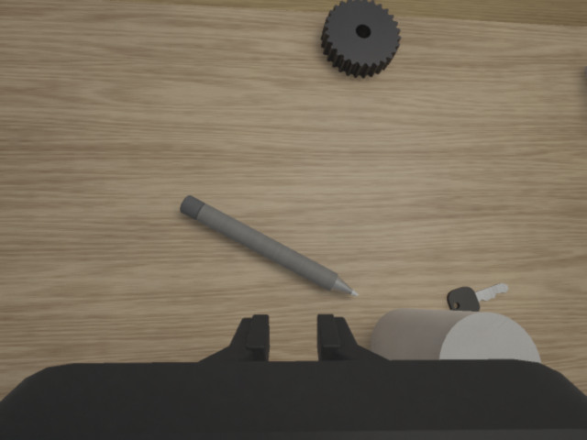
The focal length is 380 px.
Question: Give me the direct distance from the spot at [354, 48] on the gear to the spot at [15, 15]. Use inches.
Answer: That's roughly 8.6 inches.

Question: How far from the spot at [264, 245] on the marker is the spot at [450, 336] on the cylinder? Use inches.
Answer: Close to 4.4 inches.

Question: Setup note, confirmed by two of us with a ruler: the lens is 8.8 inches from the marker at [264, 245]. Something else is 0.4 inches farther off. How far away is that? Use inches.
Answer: That comes to 9.2 inches.

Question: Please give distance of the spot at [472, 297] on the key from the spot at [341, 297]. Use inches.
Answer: I get 3.3 inches.

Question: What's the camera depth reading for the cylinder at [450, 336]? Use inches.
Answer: The camera is 6 inches from the cylinder at [450, 336].

